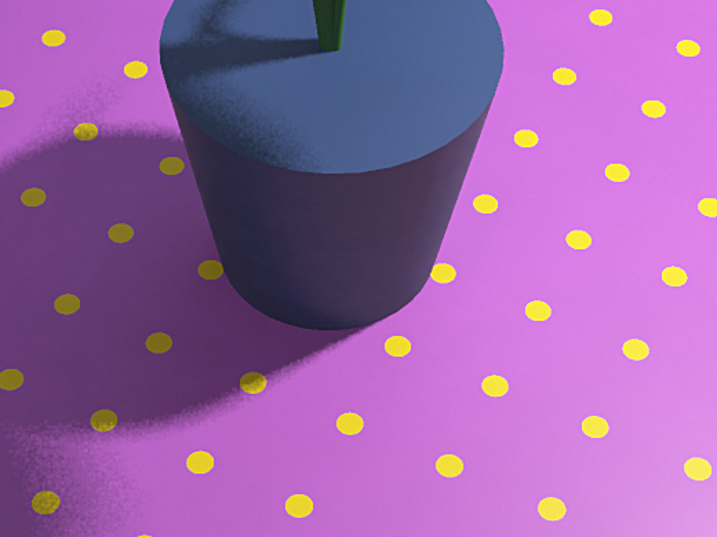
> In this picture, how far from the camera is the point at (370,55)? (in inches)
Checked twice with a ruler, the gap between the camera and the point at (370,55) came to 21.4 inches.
21.4 inches.
